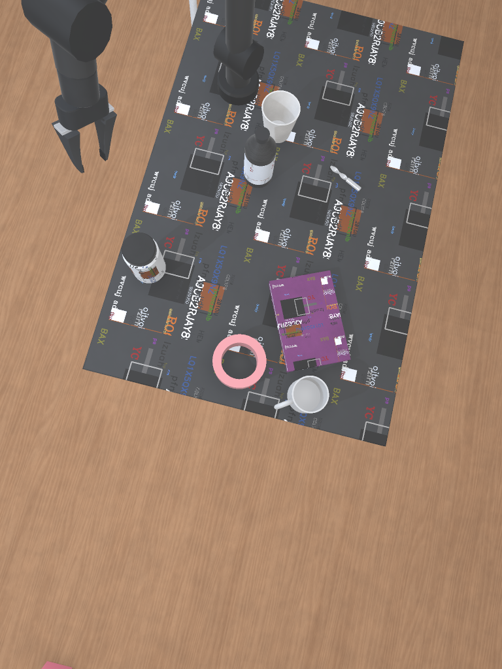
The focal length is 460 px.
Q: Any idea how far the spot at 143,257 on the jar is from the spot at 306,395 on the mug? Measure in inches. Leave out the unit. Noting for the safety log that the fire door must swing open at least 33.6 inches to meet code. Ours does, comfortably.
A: 17.4
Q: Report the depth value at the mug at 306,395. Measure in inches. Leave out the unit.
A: 39.1
